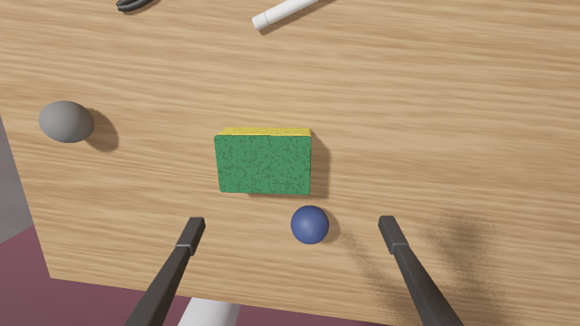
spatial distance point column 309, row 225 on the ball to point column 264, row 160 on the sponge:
8.2 cm
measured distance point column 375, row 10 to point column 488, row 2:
9.4 cm
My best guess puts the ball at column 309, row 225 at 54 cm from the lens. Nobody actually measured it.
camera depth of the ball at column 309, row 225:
26.1 cm
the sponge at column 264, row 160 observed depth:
23.9 cm
